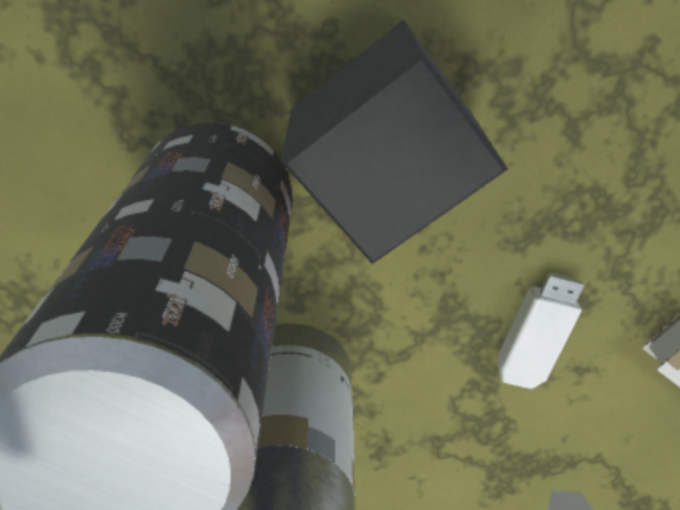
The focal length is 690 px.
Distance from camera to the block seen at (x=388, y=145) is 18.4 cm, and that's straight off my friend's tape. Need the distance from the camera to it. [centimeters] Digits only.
18.4
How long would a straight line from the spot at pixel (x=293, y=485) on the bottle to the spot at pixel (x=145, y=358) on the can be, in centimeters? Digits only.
9.9
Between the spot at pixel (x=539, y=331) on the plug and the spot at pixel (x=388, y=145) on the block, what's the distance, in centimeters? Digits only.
12
